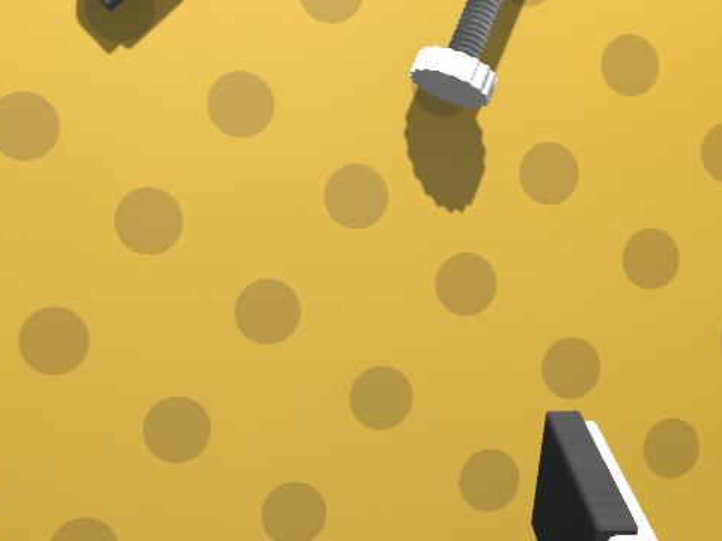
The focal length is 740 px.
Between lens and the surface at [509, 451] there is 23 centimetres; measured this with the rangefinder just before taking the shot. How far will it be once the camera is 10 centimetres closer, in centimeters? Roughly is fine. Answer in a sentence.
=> That would be 13 centimetres.
